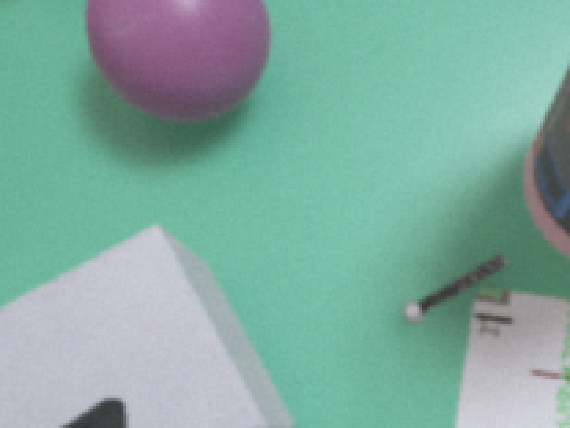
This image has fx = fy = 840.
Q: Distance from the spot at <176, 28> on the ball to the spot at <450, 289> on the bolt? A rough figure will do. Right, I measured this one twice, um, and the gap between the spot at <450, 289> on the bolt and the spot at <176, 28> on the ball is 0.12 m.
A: 0.12 m
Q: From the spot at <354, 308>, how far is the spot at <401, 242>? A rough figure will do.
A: 0.03 m
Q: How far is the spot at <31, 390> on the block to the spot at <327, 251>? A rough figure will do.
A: 0.11 m
